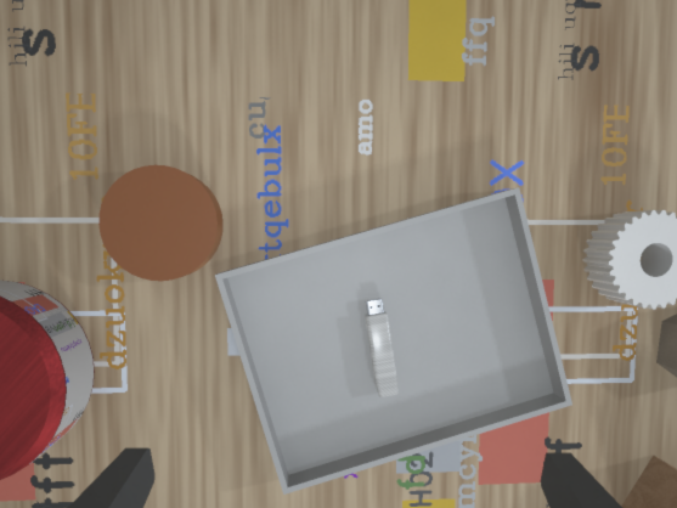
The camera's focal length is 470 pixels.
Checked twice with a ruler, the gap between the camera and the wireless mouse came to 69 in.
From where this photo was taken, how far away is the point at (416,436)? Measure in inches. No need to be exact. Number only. 9
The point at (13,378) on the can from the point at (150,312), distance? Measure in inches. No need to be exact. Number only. 2
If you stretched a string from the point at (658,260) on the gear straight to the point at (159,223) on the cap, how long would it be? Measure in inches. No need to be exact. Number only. 9
